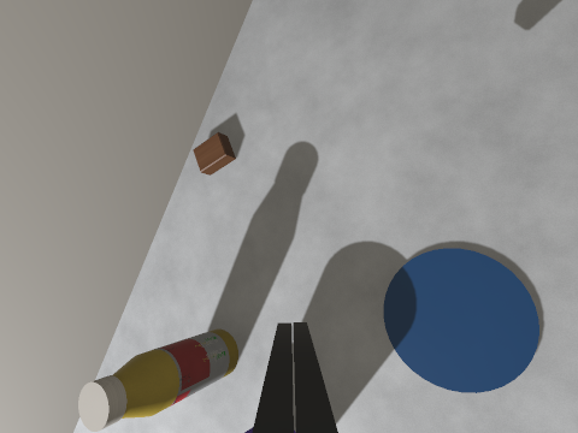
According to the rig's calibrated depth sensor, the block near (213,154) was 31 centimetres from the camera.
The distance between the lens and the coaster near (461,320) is 22.3 centimetres.
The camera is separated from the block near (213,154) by 31 centimetres.
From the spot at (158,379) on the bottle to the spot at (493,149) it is 26.6 centimetres.
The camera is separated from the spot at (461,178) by 23.3 centimetres.
